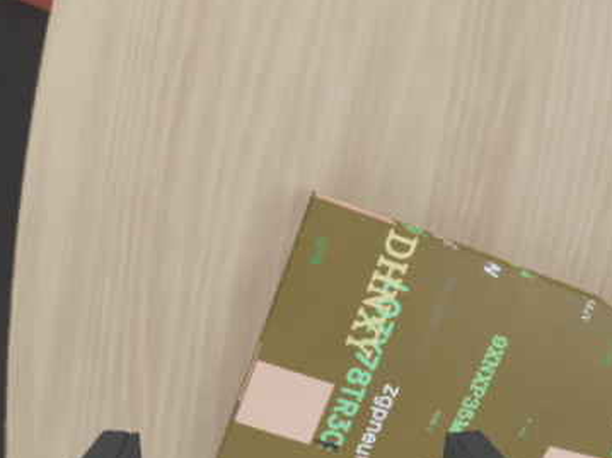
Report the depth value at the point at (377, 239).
Approx. 0.229 meters
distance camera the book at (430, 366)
Approx. 0.24 meters
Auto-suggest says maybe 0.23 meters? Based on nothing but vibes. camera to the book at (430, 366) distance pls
Approx. 0.24 meters
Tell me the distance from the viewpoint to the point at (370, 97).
Approx. 0.24 meters
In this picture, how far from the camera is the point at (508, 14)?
Approx. 0.235 meters
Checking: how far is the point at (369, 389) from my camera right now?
Approx. 0.24 meters
